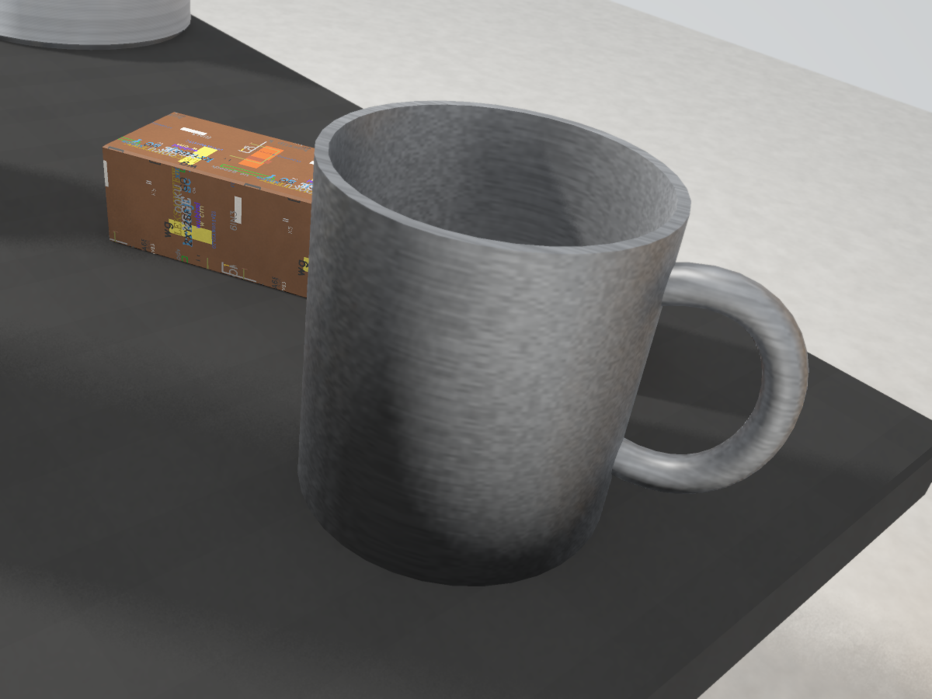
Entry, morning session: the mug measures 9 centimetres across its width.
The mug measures 9 centimetres across.
